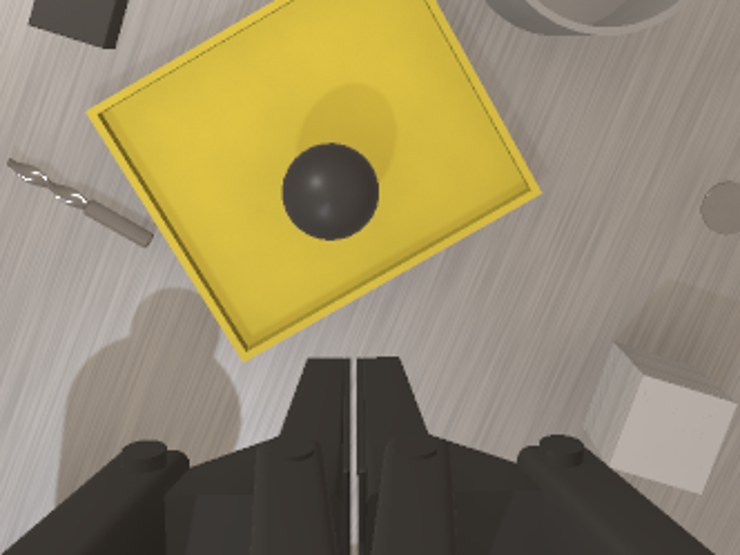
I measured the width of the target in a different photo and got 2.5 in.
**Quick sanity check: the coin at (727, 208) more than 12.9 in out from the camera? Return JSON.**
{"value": true}

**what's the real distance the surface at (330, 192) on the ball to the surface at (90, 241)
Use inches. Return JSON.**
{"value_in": 4.9}

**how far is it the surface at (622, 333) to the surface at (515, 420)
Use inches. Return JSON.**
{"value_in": 2.6}

